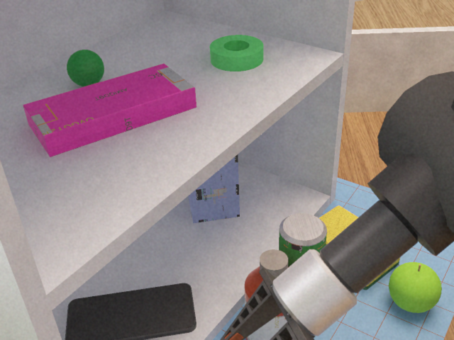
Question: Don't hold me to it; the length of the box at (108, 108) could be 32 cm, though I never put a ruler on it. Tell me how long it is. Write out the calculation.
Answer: Depth ~ 58.4 cm
Edges: (33, 132), (186, 81)
Span in the image = sqrt((186 - 33)**2 + (132 - 81)**2) = 161 px
Focal length ~ 560 px
Real span = depth * span in the image / focal length = 58.4 * 161 / 560 = 16.8 cm
